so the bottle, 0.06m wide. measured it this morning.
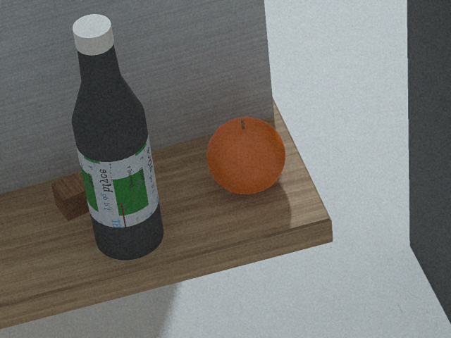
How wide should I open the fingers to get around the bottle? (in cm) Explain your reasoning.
Real span = 6.0 cm, as given
So the width is 6.0 cm.
